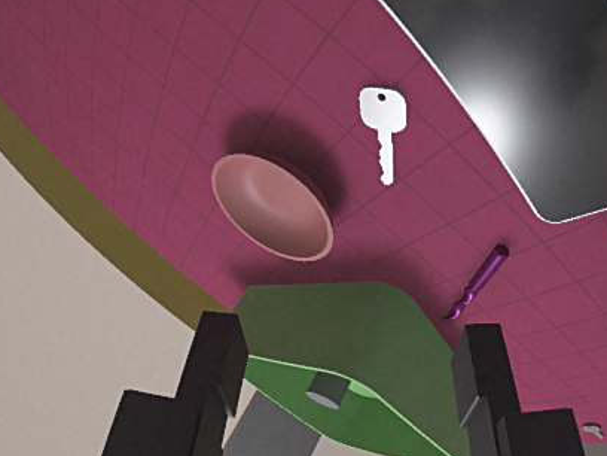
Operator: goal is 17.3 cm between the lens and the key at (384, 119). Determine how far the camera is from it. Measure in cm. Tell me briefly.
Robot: It's roughly 16.7 cm from the lens.
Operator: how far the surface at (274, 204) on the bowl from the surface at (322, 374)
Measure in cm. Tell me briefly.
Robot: They're about 17.5 cm apart.
